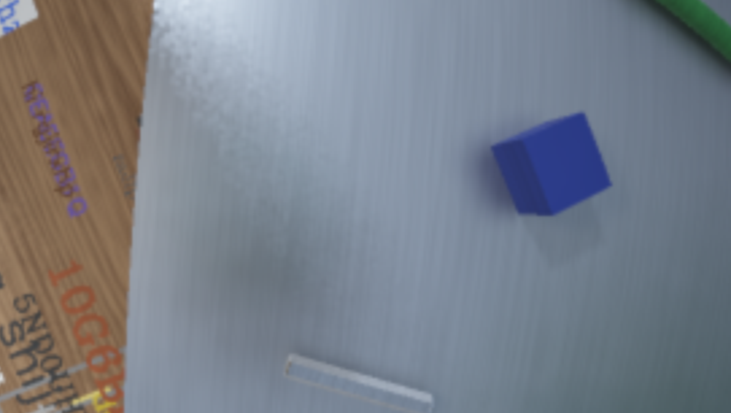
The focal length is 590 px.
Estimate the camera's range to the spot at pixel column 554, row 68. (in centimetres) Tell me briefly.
Maybe 20.7 cm.

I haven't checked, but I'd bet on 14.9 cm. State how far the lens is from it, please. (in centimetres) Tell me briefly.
It's about 20.7 cm away.

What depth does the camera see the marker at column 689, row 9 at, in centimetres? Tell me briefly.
Depth: 20.9 cm.

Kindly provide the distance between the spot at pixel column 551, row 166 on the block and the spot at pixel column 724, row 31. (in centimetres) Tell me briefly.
Estimated: 11.6 cm.

